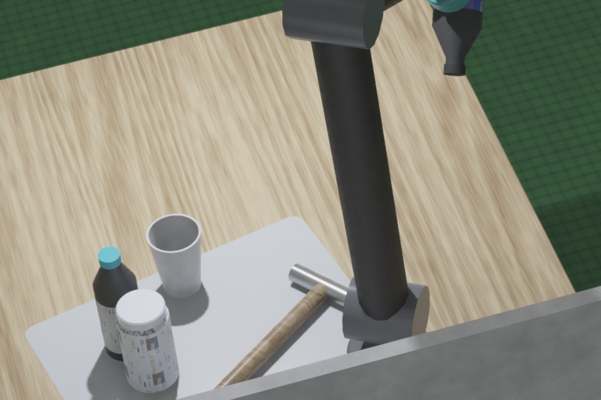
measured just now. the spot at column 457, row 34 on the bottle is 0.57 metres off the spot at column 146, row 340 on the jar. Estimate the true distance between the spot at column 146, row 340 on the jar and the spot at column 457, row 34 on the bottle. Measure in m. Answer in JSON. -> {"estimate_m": 0.57}
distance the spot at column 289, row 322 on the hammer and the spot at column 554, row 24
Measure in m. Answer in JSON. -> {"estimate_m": 1.84}
